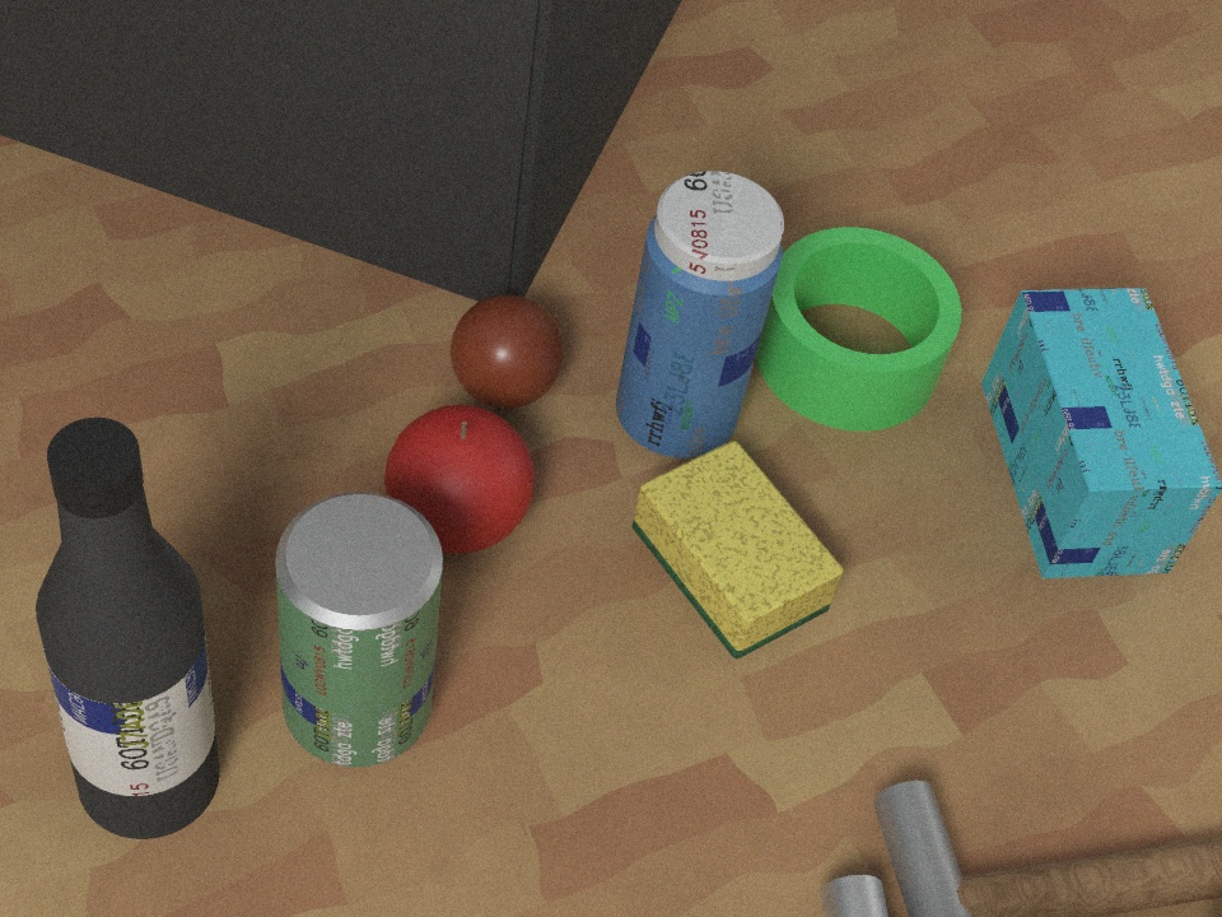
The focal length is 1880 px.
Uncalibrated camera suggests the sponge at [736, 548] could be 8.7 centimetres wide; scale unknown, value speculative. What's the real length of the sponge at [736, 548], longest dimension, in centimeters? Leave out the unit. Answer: 9.4
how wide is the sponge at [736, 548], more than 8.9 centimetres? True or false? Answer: false
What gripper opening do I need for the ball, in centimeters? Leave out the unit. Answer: 5.5
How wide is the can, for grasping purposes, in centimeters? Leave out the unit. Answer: 6.3
